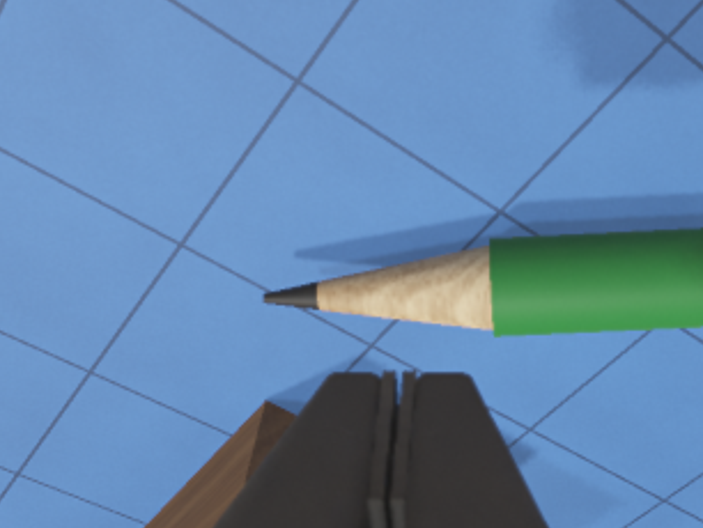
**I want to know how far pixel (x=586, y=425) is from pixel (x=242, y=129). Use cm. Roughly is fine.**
10

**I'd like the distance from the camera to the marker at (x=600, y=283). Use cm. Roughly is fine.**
15

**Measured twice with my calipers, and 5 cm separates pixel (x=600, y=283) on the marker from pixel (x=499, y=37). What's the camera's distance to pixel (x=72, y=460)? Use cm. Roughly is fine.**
24

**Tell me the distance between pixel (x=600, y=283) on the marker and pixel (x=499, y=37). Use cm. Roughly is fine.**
5

